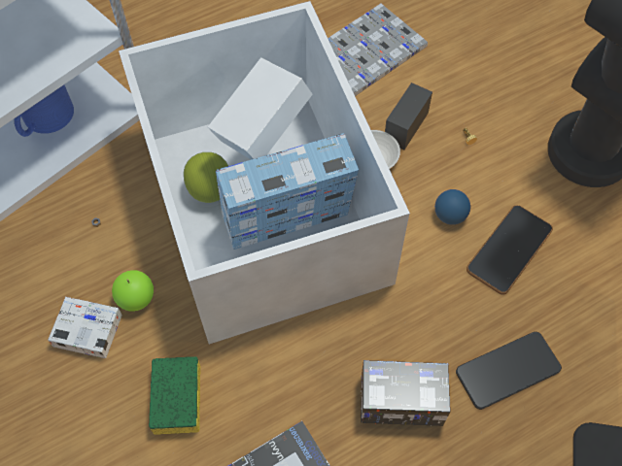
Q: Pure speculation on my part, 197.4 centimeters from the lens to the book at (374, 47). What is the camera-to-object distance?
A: 147.7 centimeters
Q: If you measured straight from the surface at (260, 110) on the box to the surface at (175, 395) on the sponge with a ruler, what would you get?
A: 42.1 centimeters
